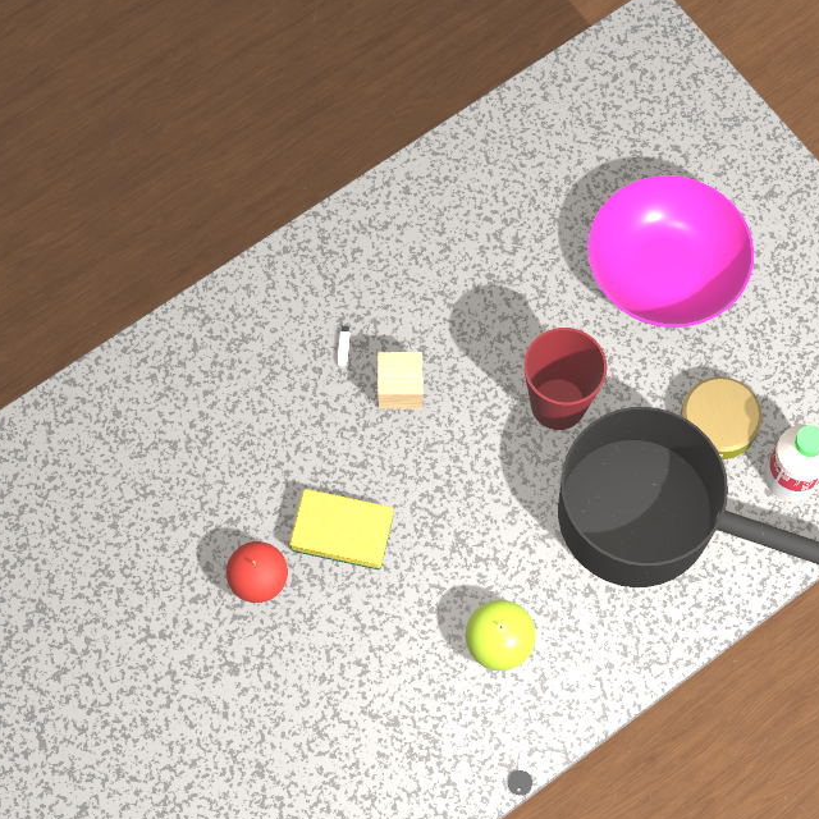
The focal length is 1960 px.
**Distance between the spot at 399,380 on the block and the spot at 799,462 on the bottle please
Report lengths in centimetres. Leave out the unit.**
43

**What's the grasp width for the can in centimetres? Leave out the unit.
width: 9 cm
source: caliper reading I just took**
9

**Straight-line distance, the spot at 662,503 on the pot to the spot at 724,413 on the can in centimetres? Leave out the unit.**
12

